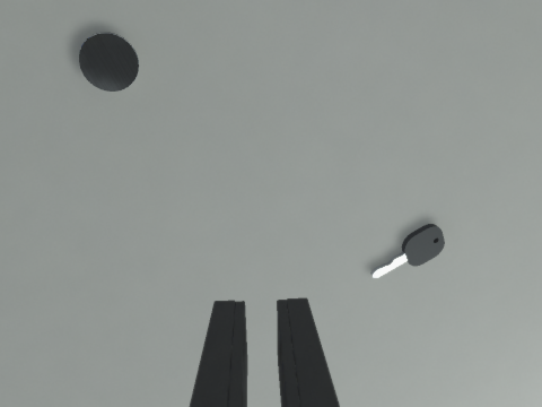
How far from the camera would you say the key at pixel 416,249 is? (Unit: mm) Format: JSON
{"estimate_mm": 260}

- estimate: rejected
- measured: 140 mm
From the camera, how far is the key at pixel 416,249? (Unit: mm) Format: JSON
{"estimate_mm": 140}

